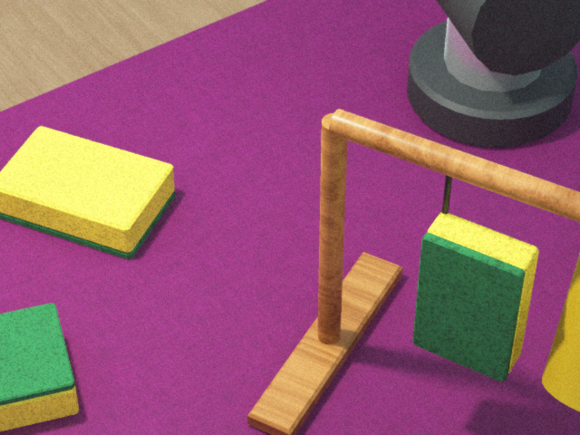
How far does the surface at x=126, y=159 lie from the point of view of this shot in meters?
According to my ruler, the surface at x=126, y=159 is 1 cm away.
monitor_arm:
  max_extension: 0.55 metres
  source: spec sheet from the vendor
It looks closer to 1.018 metres, so I'd double-check that 1 cm.

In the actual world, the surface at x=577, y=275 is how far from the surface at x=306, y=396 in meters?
approx. 0.198 metres

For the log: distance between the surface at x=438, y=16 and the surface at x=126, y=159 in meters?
approx. 0.32 metres

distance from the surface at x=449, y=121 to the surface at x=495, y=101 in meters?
approx. 0.037 metres

